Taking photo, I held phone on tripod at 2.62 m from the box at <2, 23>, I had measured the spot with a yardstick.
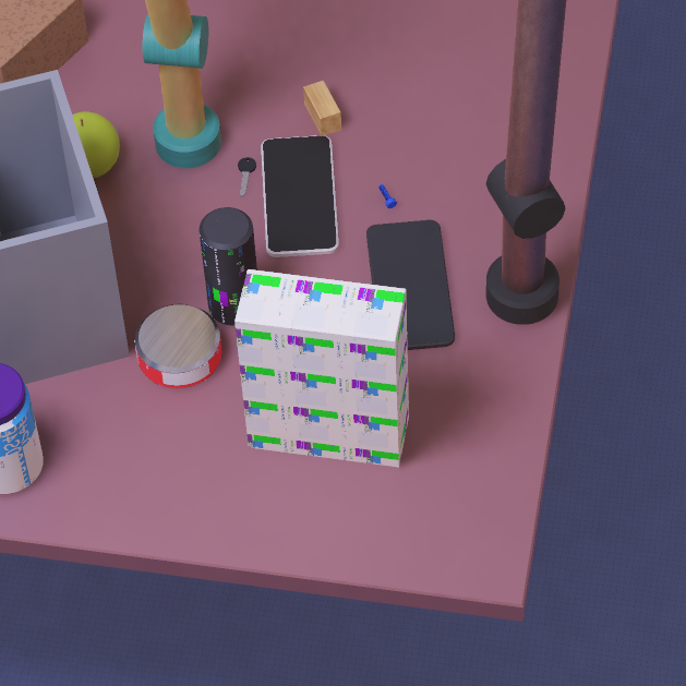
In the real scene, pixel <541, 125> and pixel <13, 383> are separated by 0.49 m, point to point.
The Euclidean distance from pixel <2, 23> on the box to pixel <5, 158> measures 0.2 m.
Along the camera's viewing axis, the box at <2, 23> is 2.62 m out.
